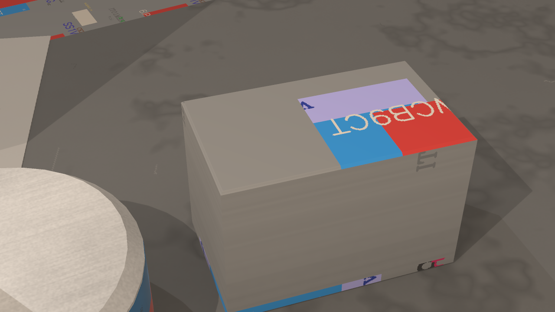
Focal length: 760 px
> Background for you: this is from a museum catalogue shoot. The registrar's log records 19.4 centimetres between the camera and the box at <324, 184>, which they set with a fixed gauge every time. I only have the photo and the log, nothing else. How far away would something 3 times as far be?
58.2 centimetres
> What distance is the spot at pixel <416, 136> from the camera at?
20.3 centimetres
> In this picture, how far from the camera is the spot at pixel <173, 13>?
36 centimetres
